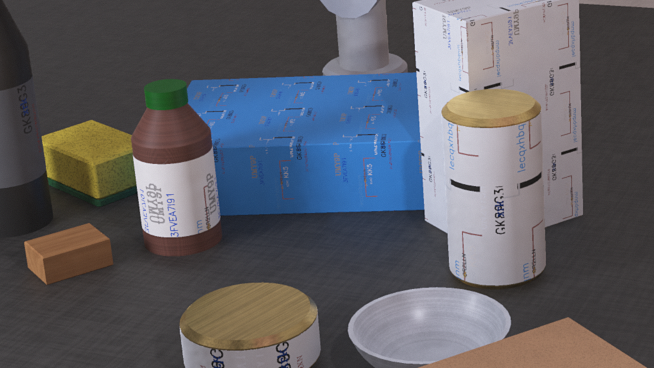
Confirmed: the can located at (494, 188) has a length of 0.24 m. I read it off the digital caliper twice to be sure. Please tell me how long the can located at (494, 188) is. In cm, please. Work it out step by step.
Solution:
Physical size ≈ 24.0 cm (given)
Answer: 24.0 cm
